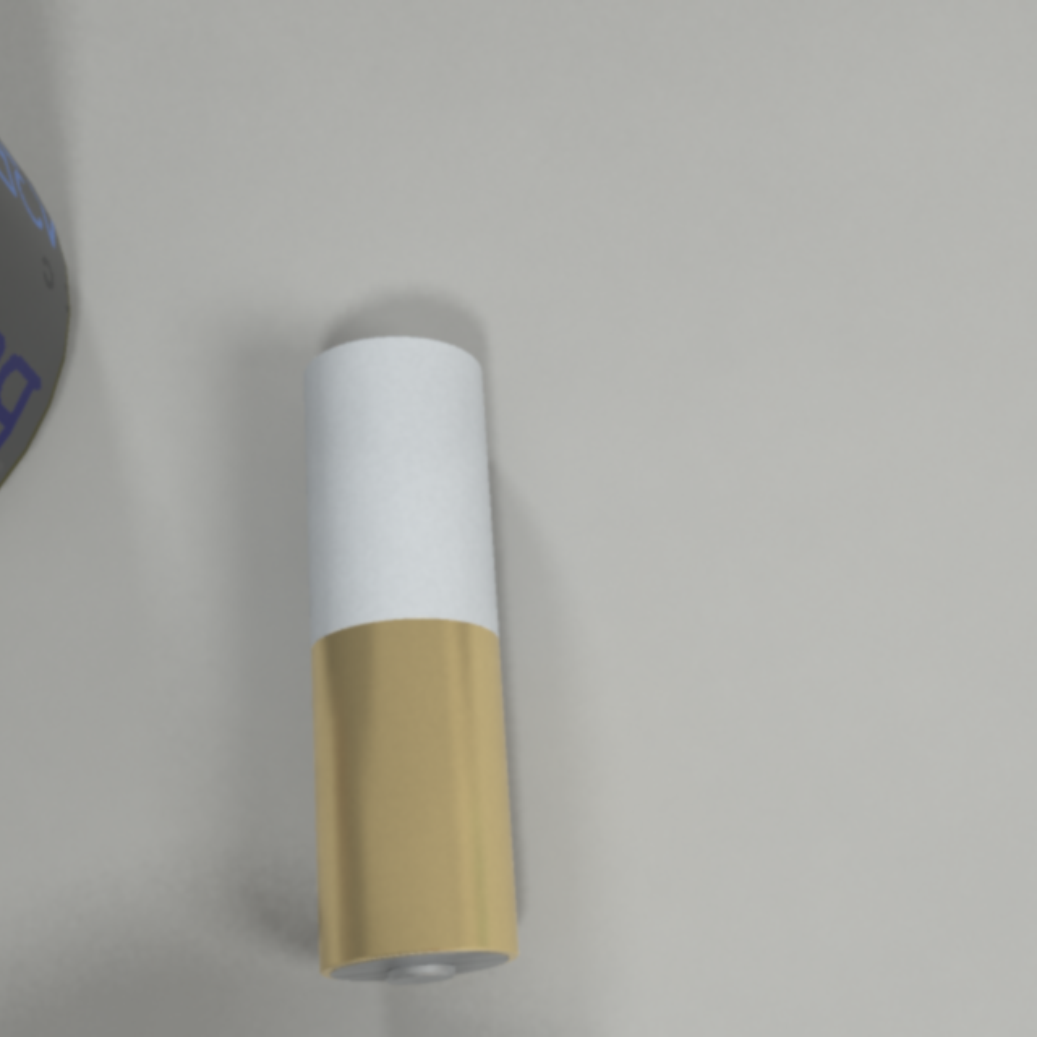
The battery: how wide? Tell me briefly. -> Approximately 0.021 m.
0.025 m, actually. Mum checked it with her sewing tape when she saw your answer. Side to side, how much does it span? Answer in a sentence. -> No need to estimate: it's 0.025 m.
